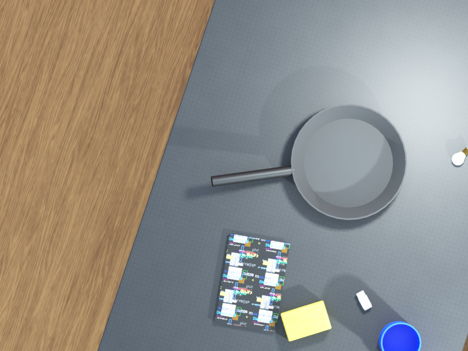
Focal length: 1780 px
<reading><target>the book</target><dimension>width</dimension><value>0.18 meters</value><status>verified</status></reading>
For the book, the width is 0.18 meters.
